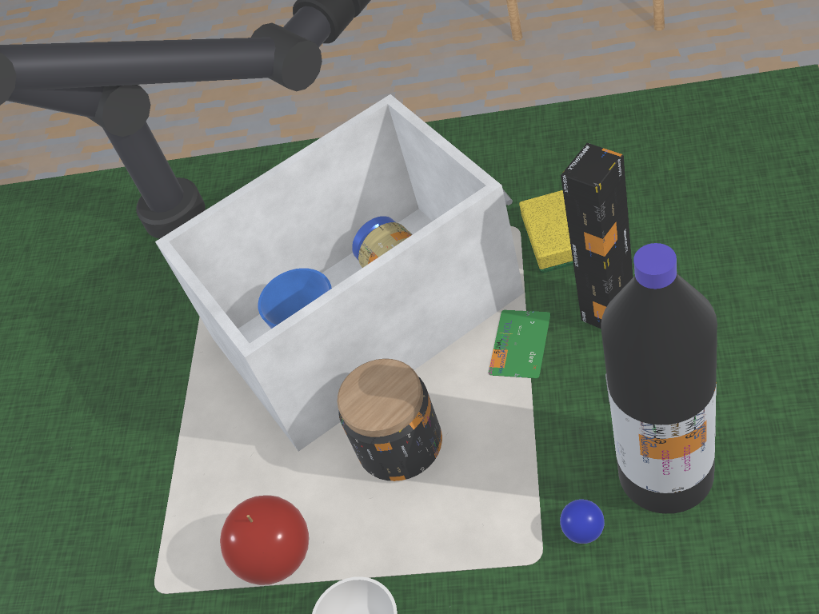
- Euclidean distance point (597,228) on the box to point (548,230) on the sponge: 194 mm
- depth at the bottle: 814 mm
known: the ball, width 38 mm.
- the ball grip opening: 38 mm
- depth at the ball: 942 mm
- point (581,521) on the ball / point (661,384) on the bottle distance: 192 mm
